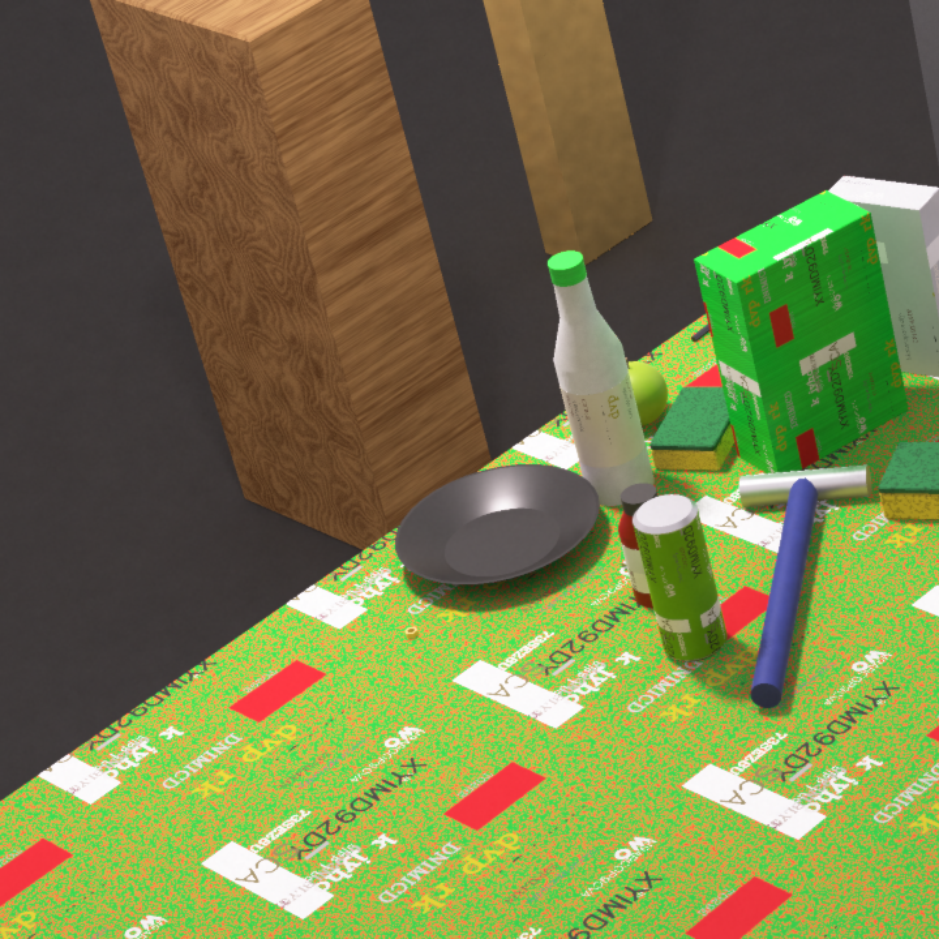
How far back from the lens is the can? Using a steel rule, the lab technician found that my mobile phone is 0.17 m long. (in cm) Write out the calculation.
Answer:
Actual size ≈ 14.2 cm
Endpoints: (660, 496), (699, 661)
Size in the image = √((699 - 660)² + (661 - 496)²) = 170 px
Focal length ≈ 3770 px
Distance from the camera = focal length · actual size / size in the image = 3770 · 14.2 / 170 = 314.9 cm
